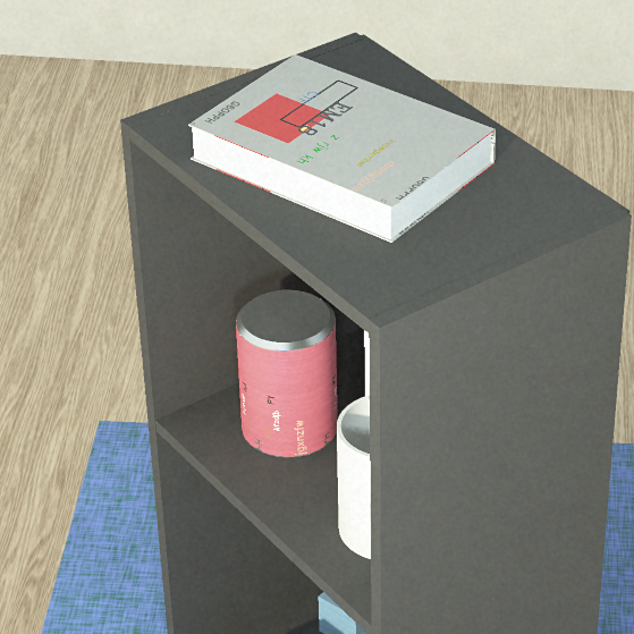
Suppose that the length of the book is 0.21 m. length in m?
0.21

